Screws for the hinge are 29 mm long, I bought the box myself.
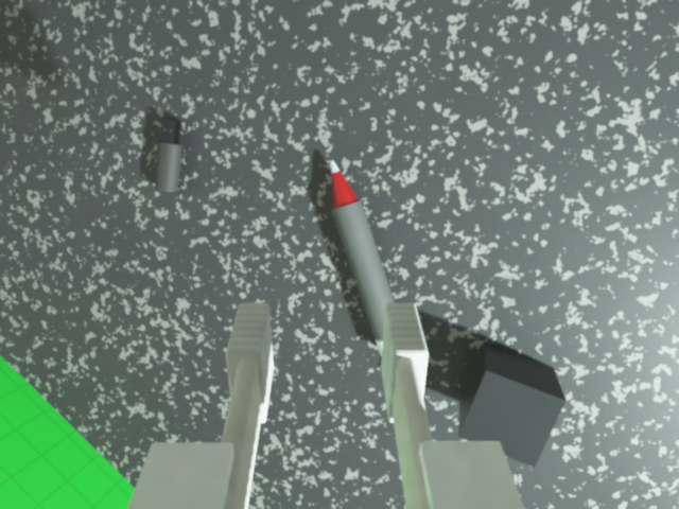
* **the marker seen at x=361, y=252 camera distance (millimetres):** 253
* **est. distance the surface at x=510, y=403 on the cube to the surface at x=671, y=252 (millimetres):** 99
